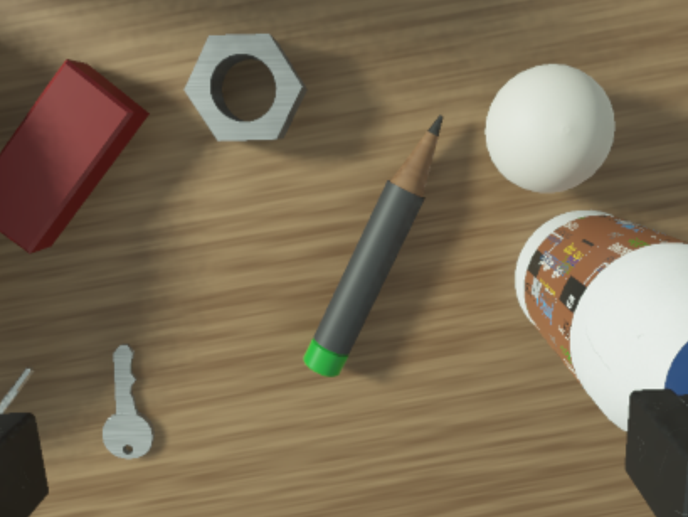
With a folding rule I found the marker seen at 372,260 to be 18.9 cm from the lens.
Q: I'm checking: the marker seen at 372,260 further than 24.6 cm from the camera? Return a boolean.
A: false
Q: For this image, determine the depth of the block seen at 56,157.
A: The camera is 18.6 cm from the block seen at 56,157.
